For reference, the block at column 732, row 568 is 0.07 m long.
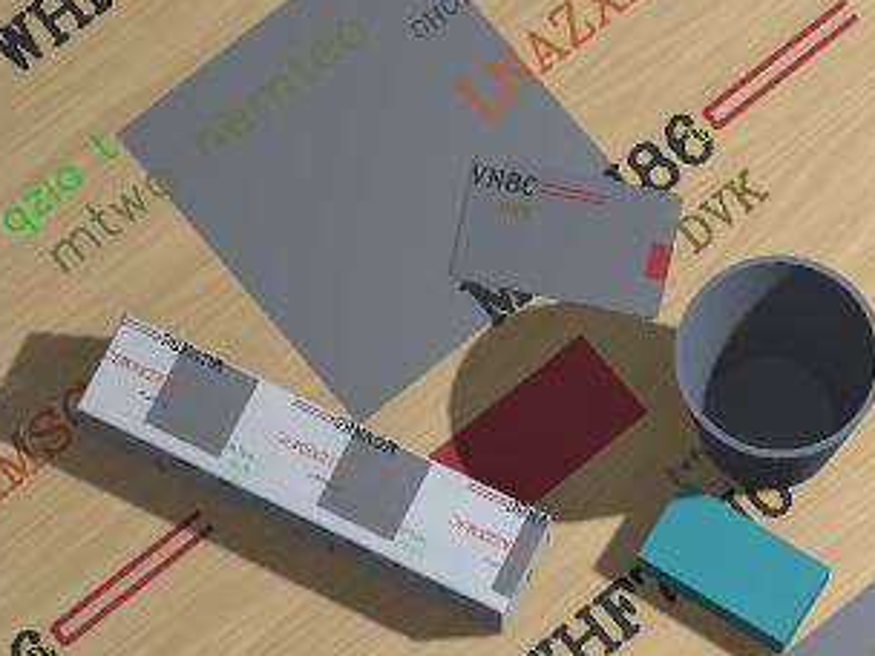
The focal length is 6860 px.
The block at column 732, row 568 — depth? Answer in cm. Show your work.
Physical size ≈ 7.0 cm (your figure)
Edges: (660, 523), (805, 611)
Size in the image = √((805 − 660)² + (611 − 523)²) = 170 px
Depth = focal length × physical size ÷ size in the image = 6860 × 7.0 ÷ 170 = 282.5 cm
